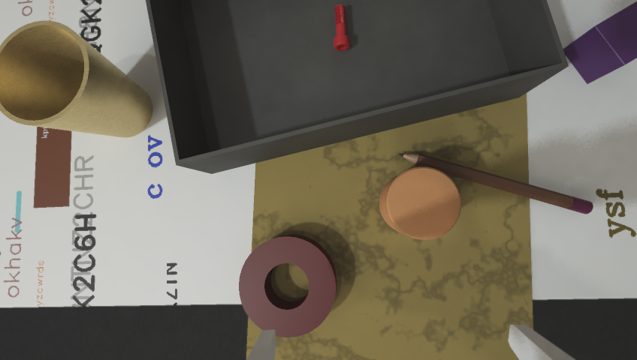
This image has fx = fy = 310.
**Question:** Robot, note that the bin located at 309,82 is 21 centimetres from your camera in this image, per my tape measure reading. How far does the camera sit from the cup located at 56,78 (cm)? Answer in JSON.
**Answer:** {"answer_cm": 19.1}

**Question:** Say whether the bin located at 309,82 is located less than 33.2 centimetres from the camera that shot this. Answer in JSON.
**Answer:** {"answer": true}

